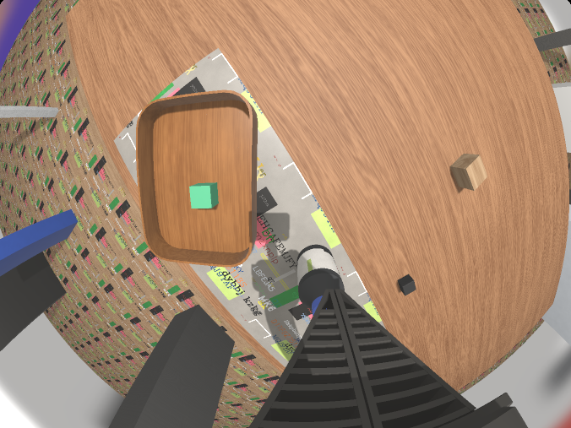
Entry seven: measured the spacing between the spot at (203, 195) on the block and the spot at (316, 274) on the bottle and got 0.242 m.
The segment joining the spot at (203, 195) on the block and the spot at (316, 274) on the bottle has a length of 0.242 m.
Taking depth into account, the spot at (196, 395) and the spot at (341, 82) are 1.992 m apart.
